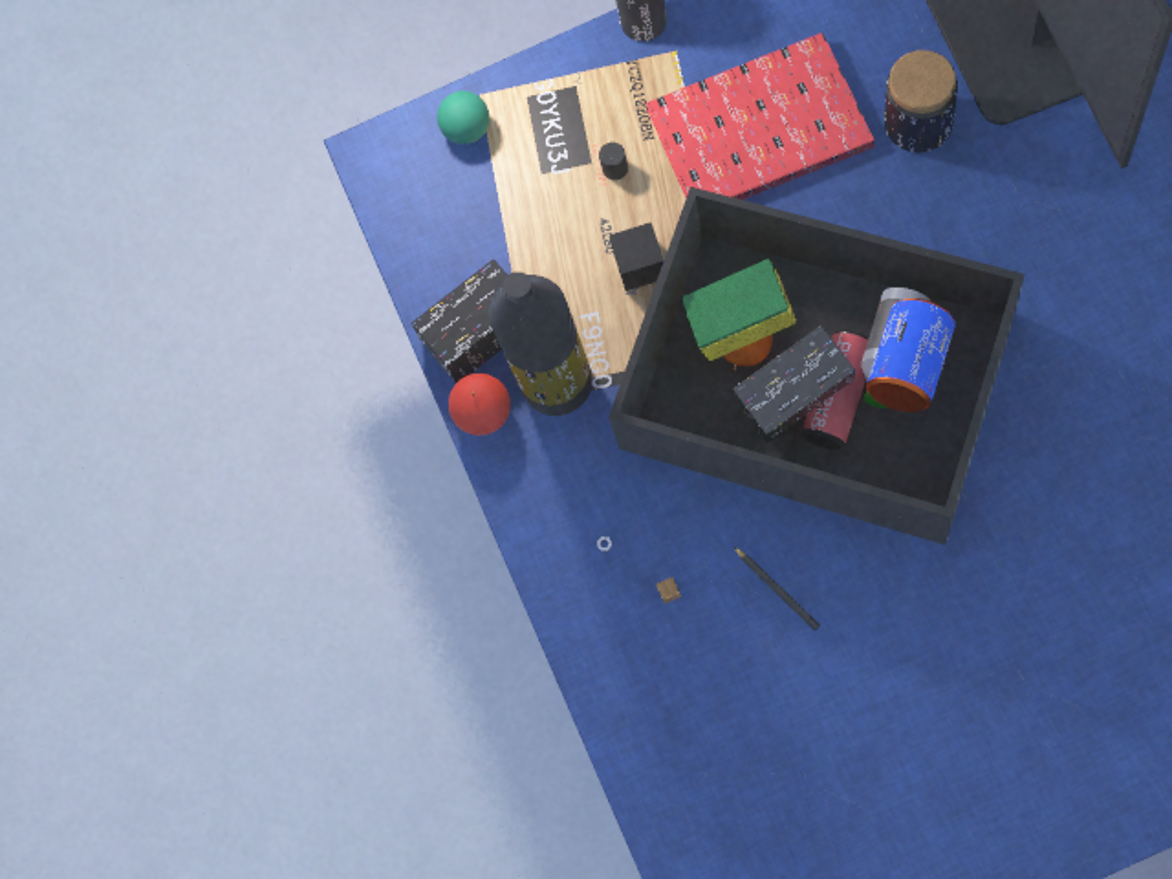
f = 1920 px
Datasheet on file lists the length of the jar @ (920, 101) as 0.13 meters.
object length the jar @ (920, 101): 0.13 meters.
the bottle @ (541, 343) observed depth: 2.17 meters.
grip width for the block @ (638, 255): 0.05 meters.
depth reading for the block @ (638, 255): 2.39 meters.
